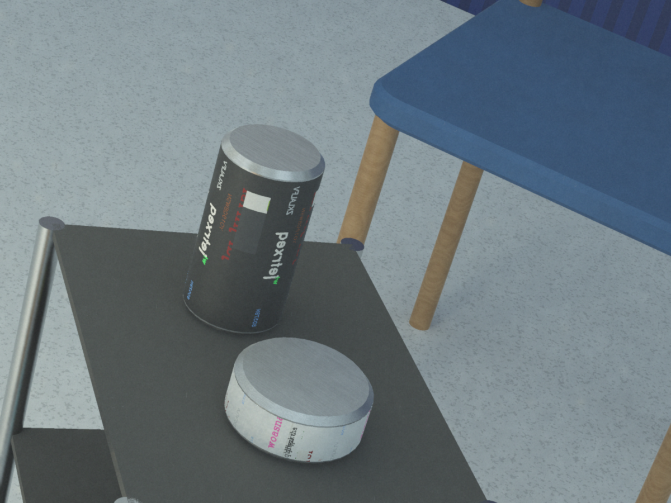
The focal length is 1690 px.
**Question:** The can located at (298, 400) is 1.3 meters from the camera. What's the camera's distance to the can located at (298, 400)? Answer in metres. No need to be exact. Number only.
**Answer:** 1.3

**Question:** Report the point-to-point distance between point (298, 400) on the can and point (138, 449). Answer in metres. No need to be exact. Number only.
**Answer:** 0.13

